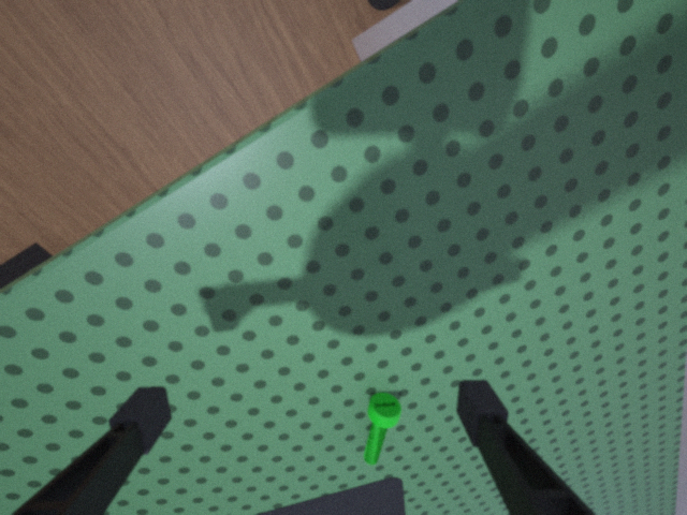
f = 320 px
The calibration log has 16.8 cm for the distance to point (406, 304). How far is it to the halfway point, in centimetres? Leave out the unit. 8.4
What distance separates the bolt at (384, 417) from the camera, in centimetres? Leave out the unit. 18
